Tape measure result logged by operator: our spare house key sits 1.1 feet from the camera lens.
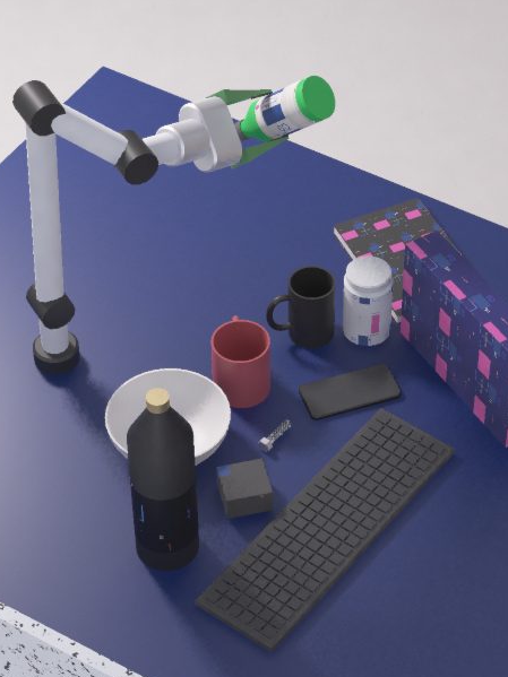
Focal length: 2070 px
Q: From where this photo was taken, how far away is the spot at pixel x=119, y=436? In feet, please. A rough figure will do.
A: 10
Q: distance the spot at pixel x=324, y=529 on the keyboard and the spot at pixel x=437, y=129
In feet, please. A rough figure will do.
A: 6
